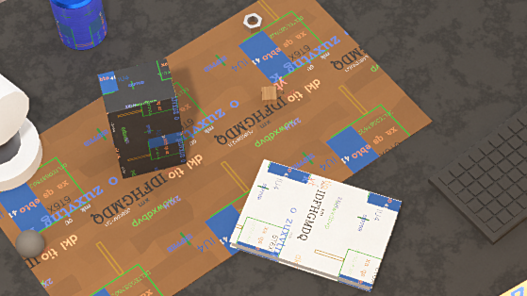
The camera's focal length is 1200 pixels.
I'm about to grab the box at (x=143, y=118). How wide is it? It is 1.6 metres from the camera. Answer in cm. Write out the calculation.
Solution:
Depth = 160.0 cm (your figure)
Opposite edges: (110, 126), (178, 110)
Size in the image = √((178 - 110)² + (126 - 110)²) = 70 px
Physical size = depth · size in the image / focal length = 160.0 · 70 / 1200 = 9.3 cm
